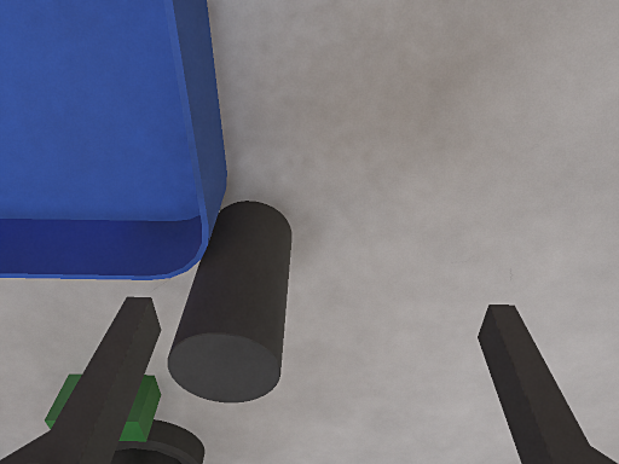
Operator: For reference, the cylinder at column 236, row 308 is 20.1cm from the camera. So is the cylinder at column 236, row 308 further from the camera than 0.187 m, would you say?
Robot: Yes.
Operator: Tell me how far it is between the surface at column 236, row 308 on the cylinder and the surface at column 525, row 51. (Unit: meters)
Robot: 0.187 m.
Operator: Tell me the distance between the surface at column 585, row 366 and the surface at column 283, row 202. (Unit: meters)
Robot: 0.29 m.
